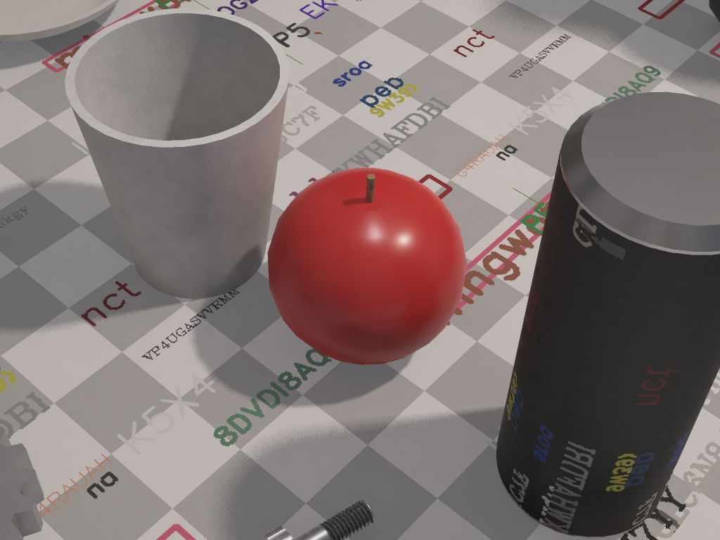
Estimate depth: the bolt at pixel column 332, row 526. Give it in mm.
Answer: 320 millimeters
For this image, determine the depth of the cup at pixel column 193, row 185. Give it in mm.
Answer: 341 millimeters
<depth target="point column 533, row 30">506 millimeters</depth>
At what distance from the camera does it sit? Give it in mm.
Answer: 506 millimeters
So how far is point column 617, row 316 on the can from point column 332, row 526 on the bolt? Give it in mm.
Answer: 113 millimeters
